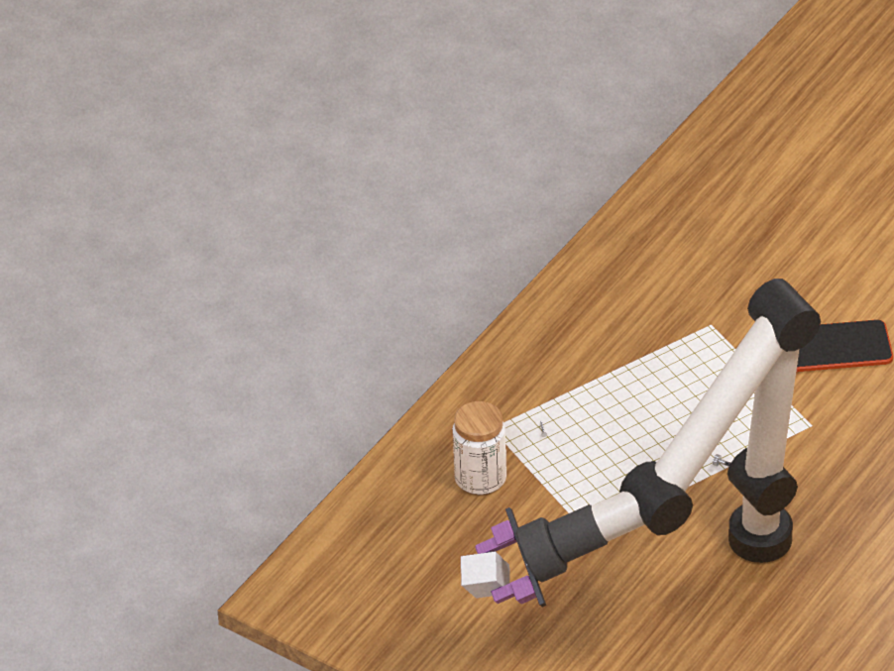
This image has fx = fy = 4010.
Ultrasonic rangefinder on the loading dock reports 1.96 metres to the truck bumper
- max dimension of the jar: 0.11 metres
